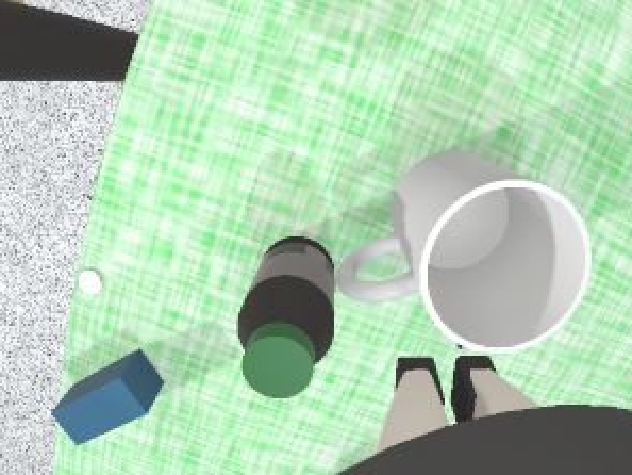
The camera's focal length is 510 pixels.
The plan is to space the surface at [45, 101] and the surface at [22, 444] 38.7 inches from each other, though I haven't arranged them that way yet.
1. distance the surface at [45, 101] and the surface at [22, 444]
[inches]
46.9
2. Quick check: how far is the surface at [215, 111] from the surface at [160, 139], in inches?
1.5
